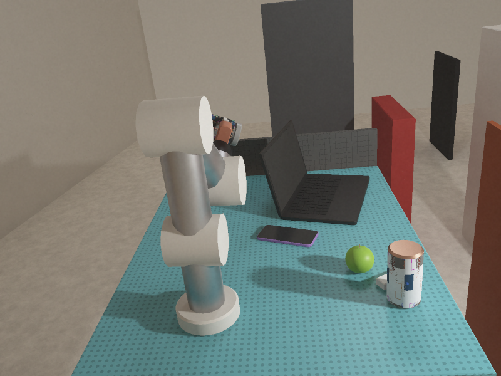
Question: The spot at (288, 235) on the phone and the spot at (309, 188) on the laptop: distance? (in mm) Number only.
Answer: 283

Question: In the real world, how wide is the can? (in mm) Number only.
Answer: 64

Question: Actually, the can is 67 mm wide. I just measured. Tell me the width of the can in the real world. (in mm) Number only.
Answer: 67

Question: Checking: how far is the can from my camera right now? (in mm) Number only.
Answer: 894

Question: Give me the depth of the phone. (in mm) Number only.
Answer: 1235

